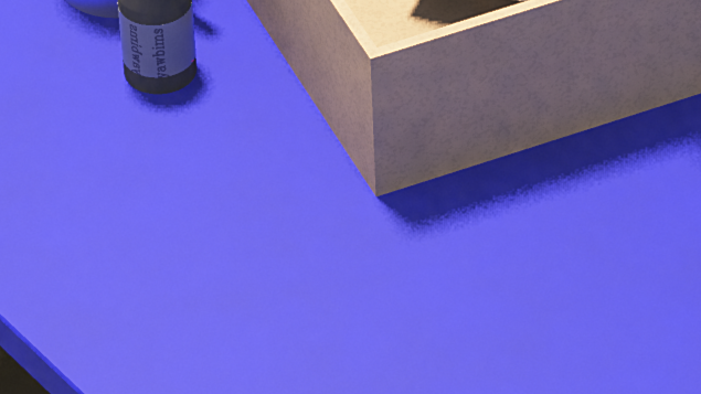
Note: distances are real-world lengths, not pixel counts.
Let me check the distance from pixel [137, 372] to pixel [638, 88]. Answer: ~40 cm.
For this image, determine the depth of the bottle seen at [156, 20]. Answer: ~339 cm.
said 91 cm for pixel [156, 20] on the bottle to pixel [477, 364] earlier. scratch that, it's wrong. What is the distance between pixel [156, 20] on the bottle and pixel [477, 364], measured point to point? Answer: ~34 cm.
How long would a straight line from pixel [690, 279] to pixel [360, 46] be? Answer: ~26 cm.
